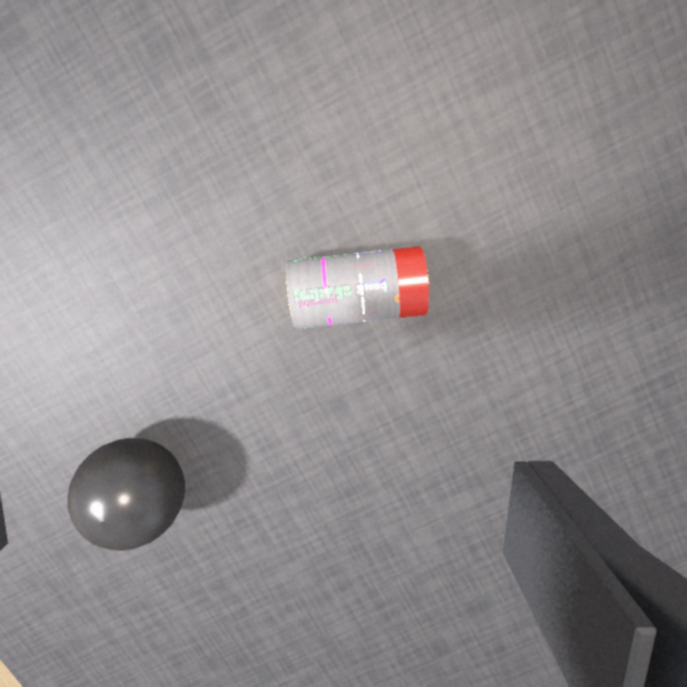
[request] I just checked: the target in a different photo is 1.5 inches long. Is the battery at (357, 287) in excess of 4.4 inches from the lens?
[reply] yes
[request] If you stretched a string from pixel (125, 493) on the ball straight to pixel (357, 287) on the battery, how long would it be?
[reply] 4.4 inches
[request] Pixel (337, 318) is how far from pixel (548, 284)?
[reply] 3.5 inches
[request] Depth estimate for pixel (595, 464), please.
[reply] 8.6 inches
